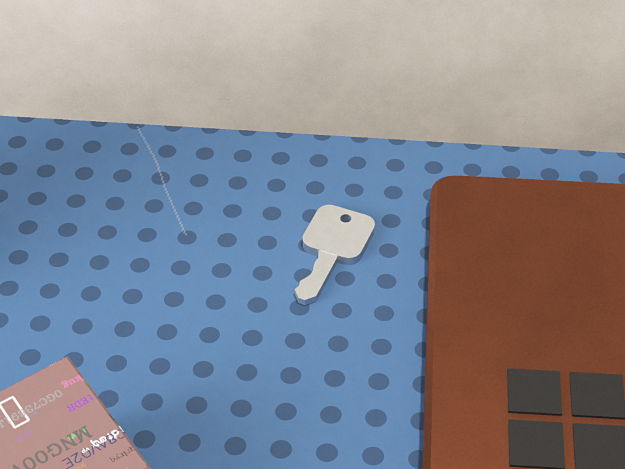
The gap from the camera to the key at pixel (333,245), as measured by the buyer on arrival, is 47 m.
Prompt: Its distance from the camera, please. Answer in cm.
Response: It looks closer to 47 cm, so I'd double-check that 47 m.

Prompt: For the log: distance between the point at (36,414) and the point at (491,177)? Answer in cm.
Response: Roughly 18.3 cm

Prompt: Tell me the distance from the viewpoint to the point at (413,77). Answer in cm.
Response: Roughly 67.5 cm

